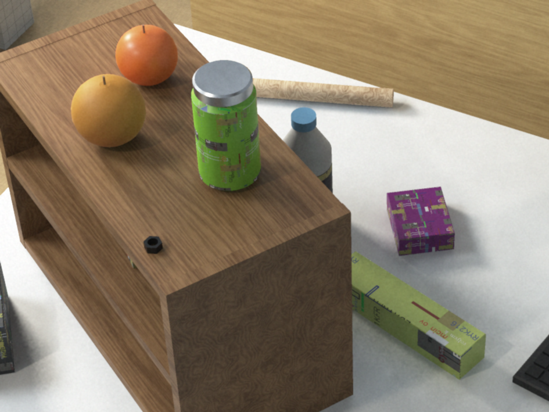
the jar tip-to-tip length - 0.4 feet
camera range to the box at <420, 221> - 6.5 feet
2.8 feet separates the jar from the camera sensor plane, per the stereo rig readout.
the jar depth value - 2.8 feet
